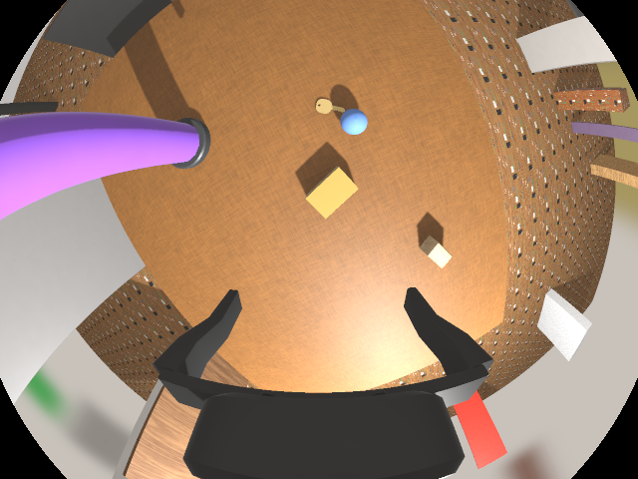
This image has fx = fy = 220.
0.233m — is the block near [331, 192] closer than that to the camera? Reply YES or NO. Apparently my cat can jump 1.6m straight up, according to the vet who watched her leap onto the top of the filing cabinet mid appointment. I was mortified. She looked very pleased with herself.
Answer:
NO
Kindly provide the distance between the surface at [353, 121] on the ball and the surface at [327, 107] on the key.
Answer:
Taking depth into account, the surface at [353, 121] on the ball and the surface at [327, 107] on the key are 0.058m apart.
